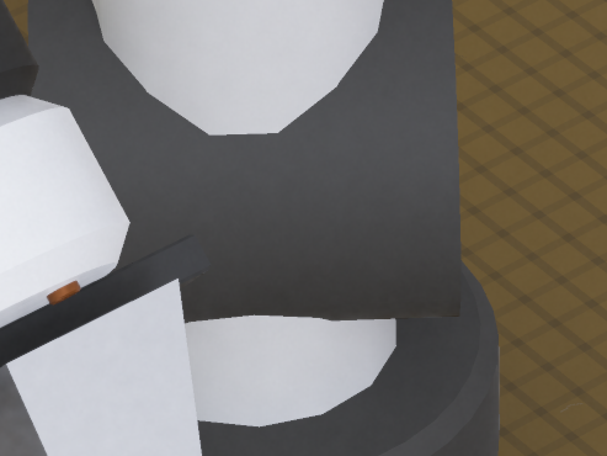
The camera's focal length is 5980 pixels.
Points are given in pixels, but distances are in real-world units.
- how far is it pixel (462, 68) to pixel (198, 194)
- about 0.21 m
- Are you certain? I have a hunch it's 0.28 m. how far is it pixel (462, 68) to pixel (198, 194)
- about 0.21 m
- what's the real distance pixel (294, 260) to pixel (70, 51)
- about 0.06 m
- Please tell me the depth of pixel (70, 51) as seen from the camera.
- about 1.25 m
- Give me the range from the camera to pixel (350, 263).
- about 1.26 m
